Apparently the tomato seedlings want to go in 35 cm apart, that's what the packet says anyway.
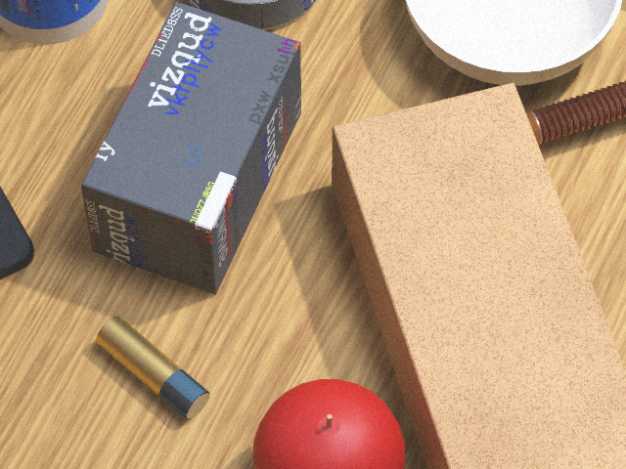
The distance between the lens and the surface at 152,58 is 123 cm.
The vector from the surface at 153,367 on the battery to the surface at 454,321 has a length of 16 cm.
